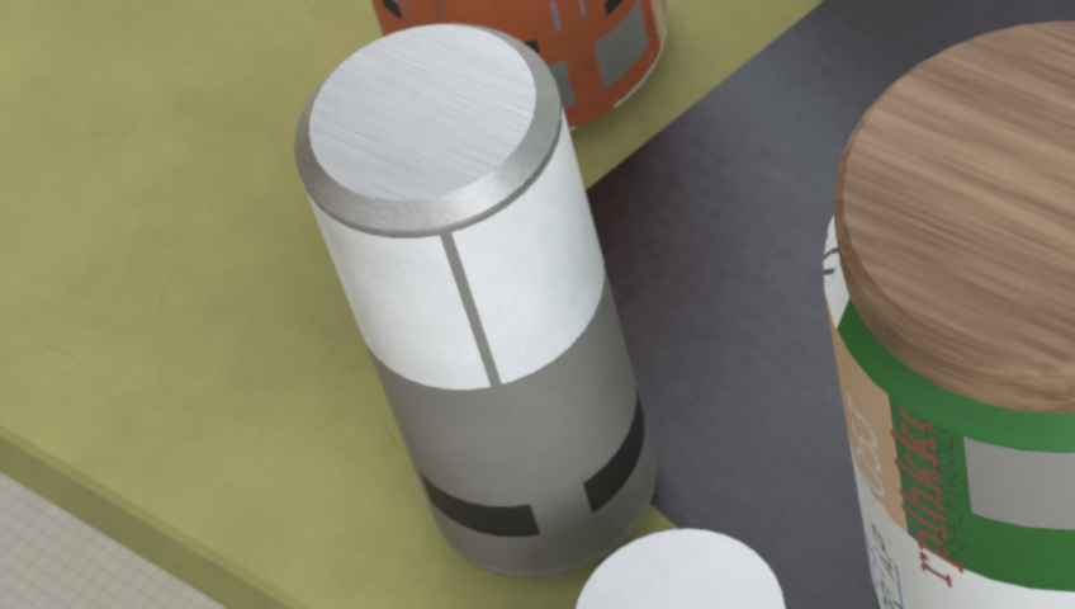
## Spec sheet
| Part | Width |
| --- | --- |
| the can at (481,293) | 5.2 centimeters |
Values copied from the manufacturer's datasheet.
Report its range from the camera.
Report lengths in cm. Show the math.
Physical size ~ 5.2 cm, as given
Endpoints: (361, 334), (605, 269)
Apparent size = sqrt((605 - 361)**2 + (334 - 269)**2) = 253 px
Focal length ~ 2740 px
Distance from the camera = focal length * physical size / apparent size = 2740 * 5.2 / 253 = 56.3 cm
